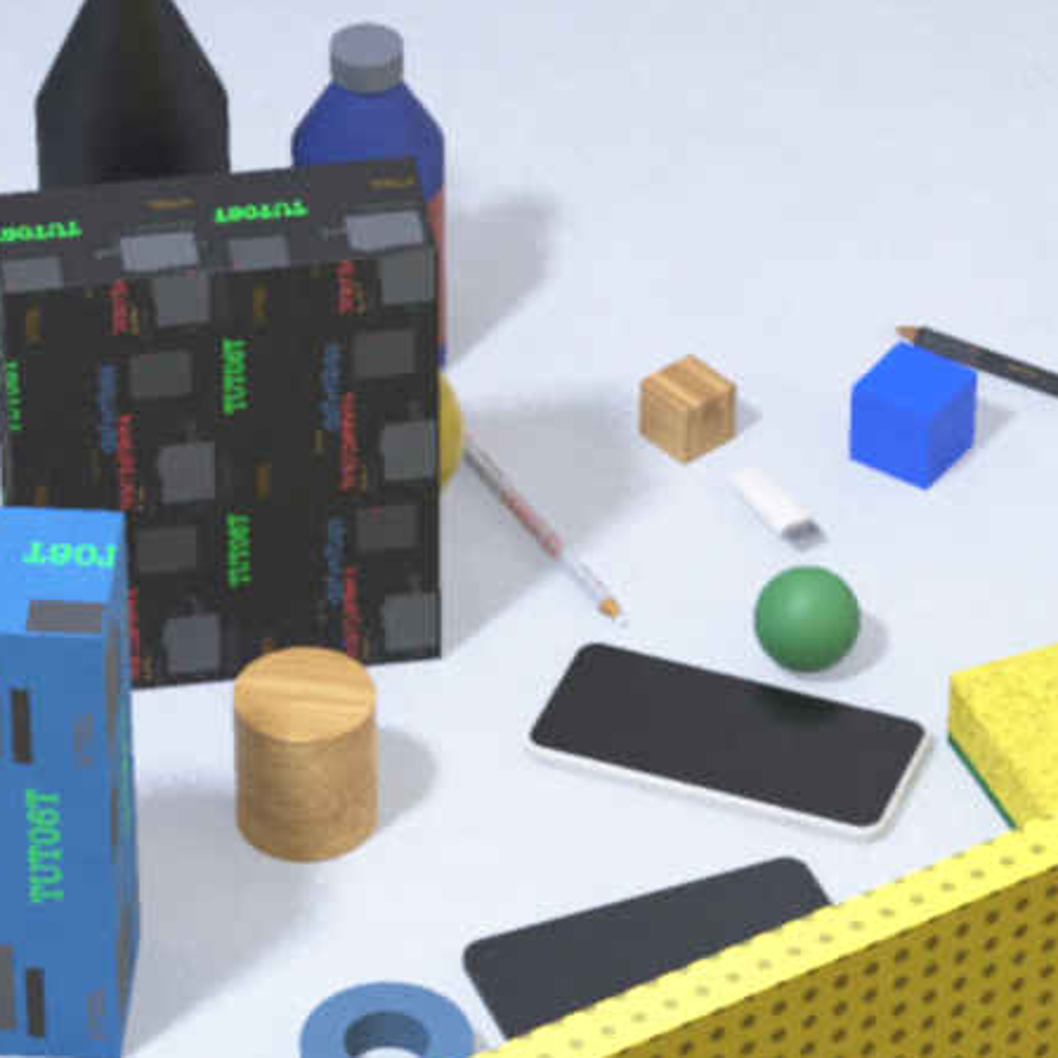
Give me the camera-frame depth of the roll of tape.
around 2.81 meters

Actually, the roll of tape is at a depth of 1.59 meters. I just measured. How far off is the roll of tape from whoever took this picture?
1.59 meters

